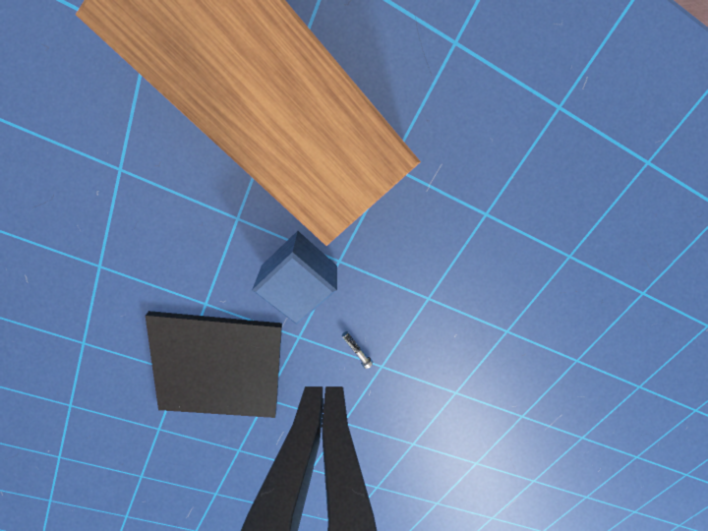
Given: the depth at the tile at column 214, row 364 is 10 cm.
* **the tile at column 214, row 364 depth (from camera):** 10 cm
